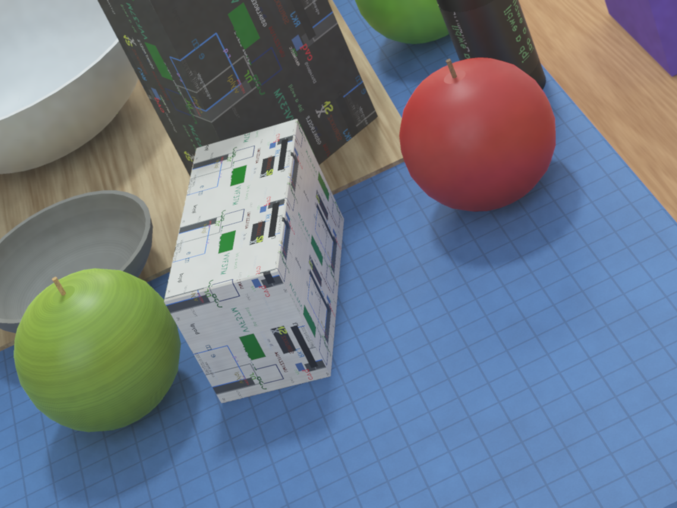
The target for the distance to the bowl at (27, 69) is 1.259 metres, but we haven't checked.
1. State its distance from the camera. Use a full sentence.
The range from the camera to the bowl at (27, 69) is 1.168 metres.
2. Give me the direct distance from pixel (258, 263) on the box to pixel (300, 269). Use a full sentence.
From pixel (258, 263) on the box to pixel (300, 269) it is 0.033 metres.
